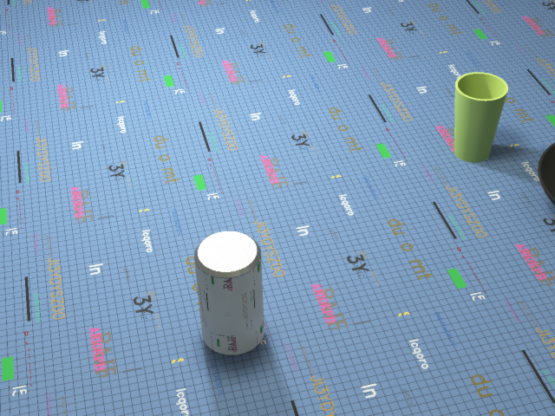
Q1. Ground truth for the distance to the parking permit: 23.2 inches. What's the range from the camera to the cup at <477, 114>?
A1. ~44.8 inches

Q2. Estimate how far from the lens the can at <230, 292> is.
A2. ~34.9 inches

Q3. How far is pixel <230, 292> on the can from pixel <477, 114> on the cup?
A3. ~17.1 inches

